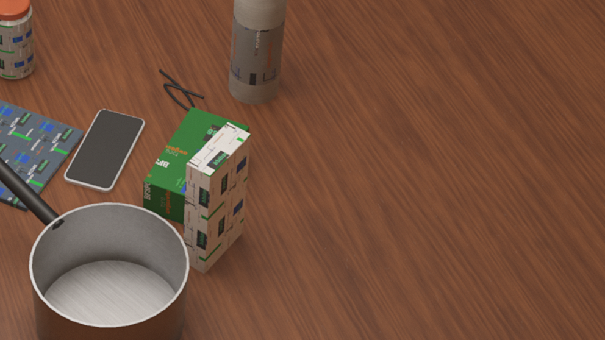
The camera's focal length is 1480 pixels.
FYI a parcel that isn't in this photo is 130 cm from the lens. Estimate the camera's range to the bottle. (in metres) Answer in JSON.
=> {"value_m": 2.11}
